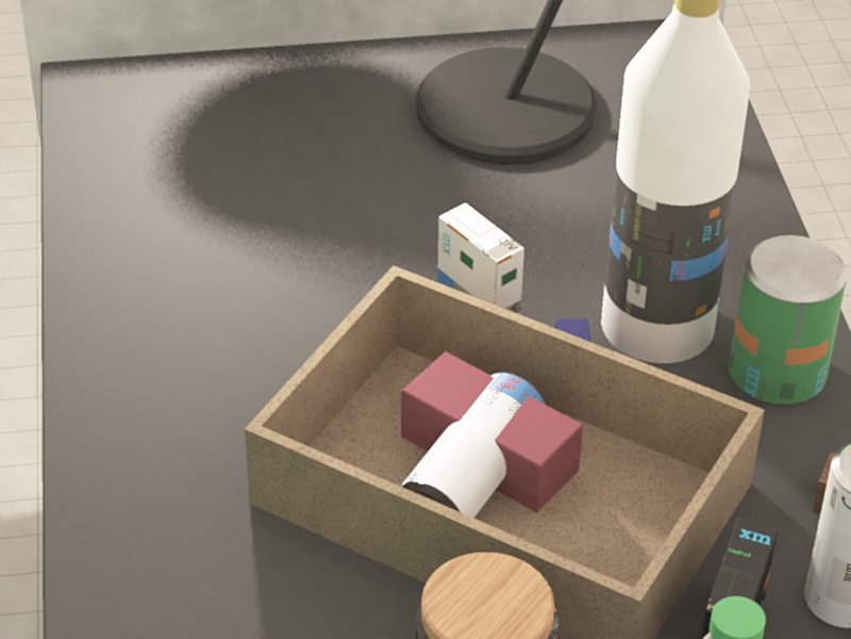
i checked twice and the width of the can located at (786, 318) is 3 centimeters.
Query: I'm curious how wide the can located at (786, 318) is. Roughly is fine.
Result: Measured across, the can located at (786, 318) comes to 3 centimeters.
